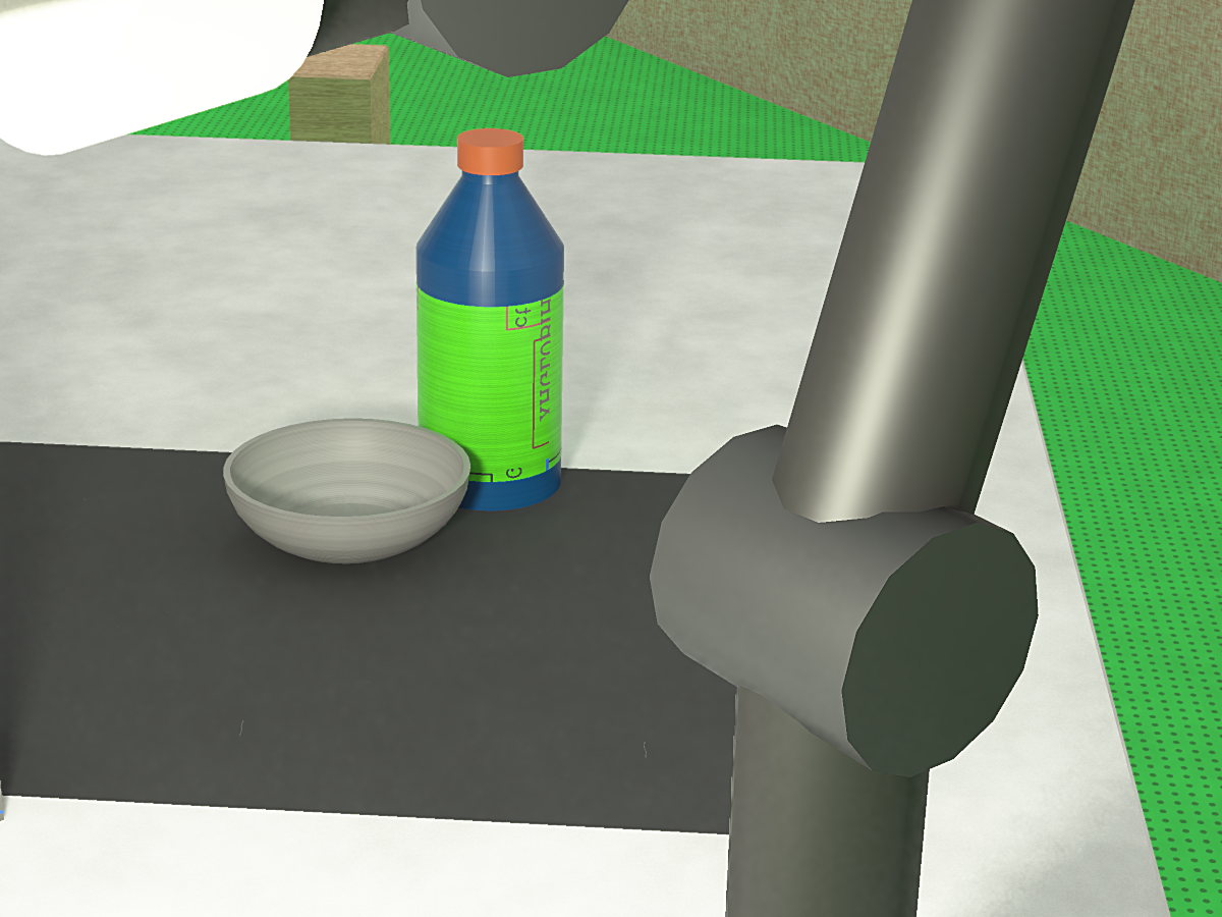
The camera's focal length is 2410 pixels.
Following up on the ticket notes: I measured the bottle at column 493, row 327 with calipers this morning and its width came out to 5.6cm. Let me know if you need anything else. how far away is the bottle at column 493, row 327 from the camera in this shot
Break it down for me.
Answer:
Real size = 5.6 cm, as given
Edges: (417, 319), (562, 319)
Apparent size = 562 - 417 = 145 px
Depth = focal length * real size / apparent size = 2410 * 5.6 / 145 = 93.1 cm
